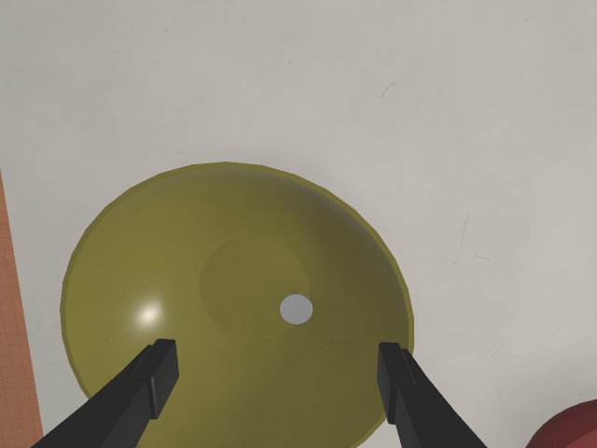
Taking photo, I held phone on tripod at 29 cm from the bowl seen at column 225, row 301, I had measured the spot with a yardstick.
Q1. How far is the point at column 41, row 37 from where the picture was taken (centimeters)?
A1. about 25.2 cm

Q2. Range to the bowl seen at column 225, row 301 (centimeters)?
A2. 29 cm

